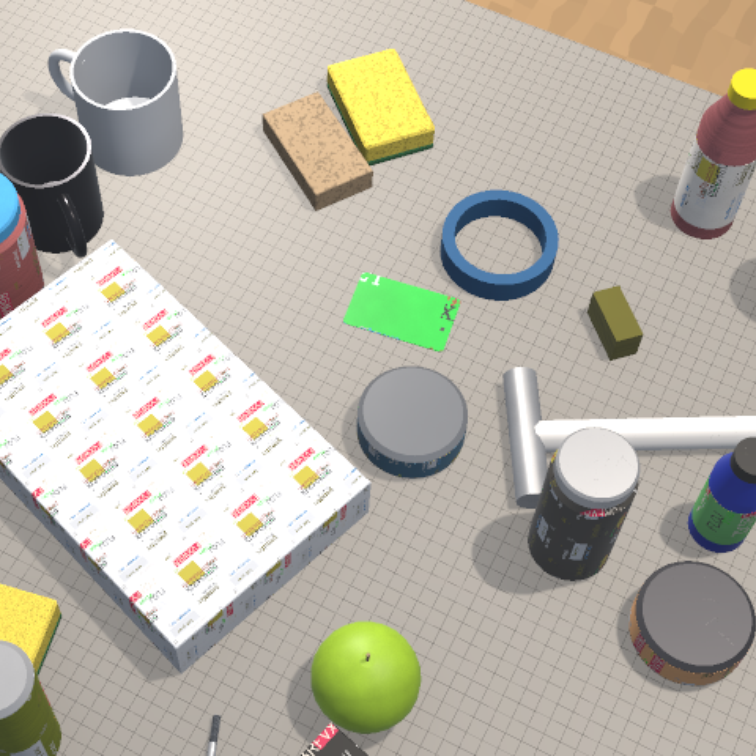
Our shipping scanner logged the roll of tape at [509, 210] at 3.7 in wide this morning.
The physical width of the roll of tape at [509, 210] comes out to 3.7 in.
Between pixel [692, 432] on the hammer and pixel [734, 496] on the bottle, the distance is 4.1 in.
